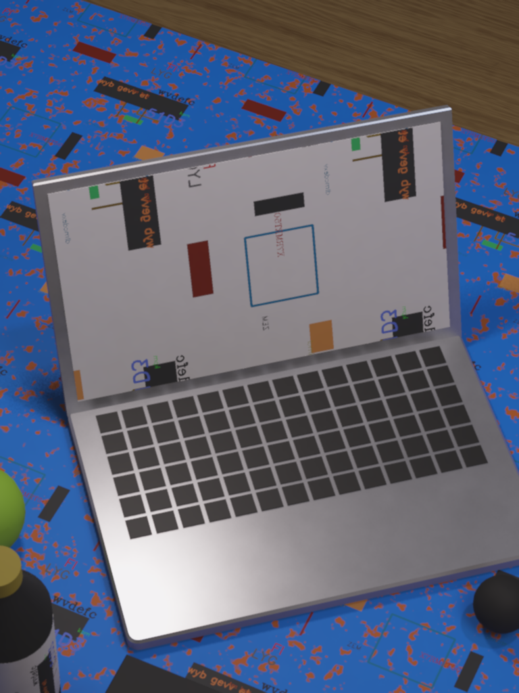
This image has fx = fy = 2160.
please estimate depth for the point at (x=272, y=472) 1.54 metres
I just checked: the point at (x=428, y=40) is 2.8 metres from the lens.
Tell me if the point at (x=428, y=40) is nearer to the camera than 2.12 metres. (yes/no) No
